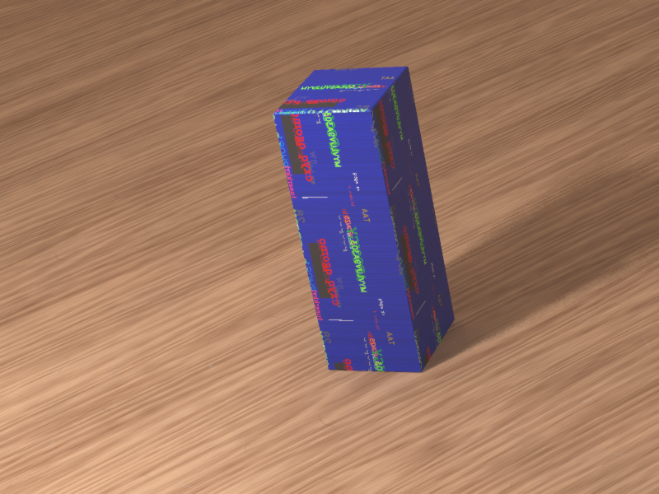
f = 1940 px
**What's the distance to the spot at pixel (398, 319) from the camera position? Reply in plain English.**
4.2 ft or so.

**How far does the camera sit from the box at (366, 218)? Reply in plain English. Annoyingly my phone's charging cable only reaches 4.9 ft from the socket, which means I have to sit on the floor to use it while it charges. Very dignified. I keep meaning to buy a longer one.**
It's roughly 4.1 ft from the lens.

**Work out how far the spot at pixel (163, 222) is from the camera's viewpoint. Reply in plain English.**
Close to 5.3 ft.

